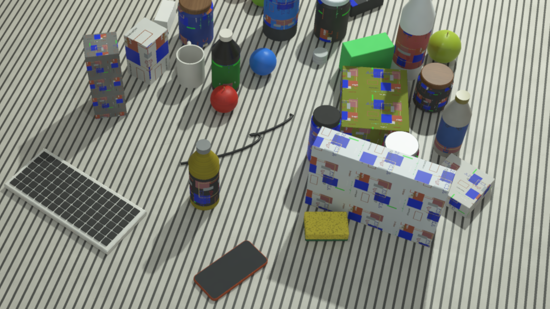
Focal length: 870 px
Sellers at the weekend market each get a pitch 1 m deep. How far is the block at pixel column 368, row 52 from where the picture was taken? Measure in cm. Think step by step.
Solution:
Physical size ~ 12.7 cm
Opposite edges: (340, 52), (394, 50)
Apparent size = sqrt((394 - 340)**2 + (52 - 50)**2) = 54 px
Depth = focal length * physical size / apparent size = 870 * 12.7 / 54 = 204.6 cm
